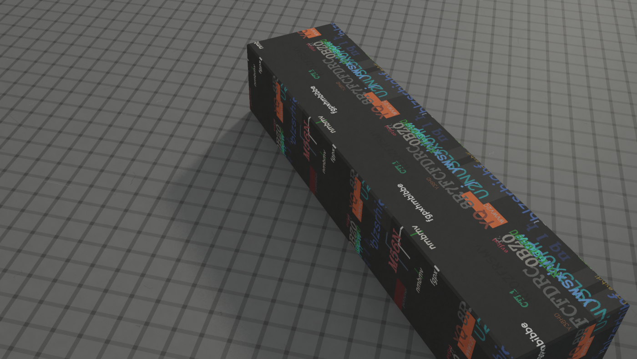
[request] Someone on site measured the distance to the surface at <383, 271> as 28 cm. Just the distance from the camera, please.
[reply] It's 28 cm.
